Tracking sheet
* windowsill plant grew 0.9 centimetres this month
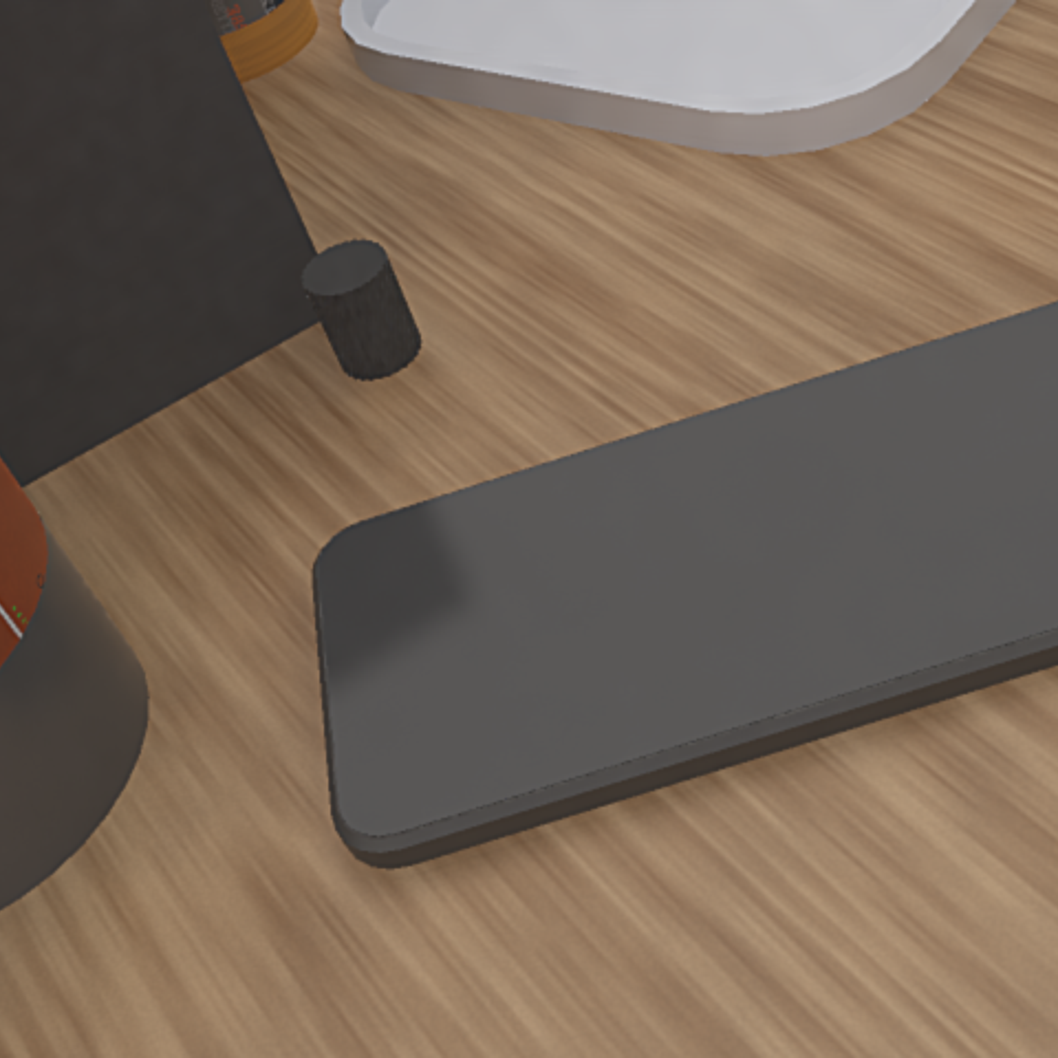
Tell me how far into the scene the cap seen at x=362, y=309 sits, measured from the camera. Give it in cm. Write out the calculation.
Real span ≈ 3.0 cm
Edge pixels: (333, 245), (392, 373)
Span in pixels = sqrt((392 - 333)^2 + (373 - 245)^2) = 141 px
Focal length ≈ 1660 px
Depth = focal length * real span / span in pixels = 1660 * 3.0 / 141 = 35.3 cm
